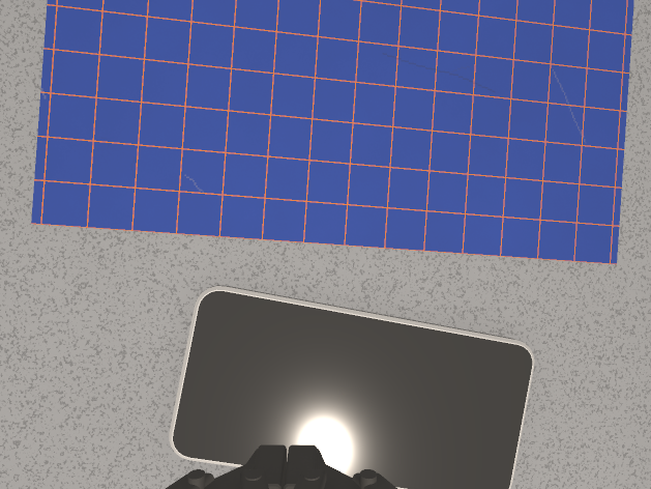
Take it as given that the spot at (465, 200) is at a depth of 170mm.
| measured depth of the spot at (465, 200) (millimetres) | 170 |
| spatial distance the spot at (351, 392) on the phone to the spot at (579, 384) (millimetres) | 85 |
